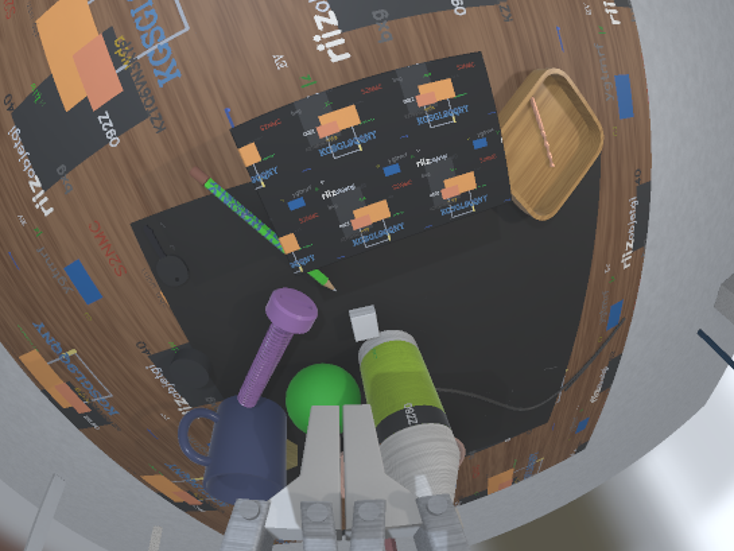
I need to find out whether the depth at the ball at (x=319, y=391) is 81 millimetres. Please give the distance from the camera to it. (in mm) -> about 255 millimetres
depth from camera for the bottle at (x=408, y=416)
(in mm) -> about 214 millimetres
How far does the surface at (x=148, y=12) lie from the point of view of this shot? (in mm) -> about 145 millimetres
